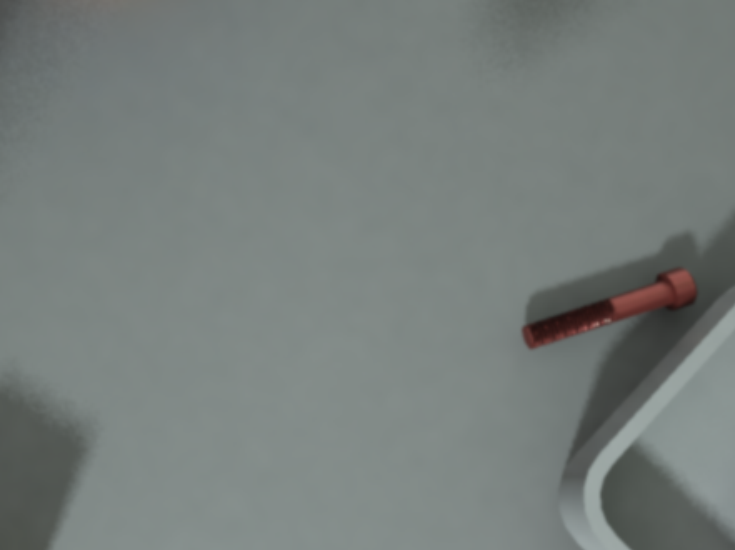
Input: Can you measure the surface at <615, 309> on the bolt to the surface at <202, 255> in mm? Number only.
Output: 128
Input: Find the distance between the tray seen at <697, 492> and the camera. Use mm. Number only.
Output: 252
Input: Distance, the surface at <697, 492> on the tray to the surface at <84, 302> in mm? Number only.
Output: 193
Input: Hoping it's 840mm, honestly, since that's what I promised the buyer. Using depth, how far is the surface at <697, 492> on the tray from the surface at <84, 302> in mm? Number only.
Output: 193
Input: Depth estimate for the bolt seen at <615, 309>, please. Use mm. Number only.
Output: 257
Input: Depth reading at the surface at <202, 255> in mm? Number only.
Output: 263
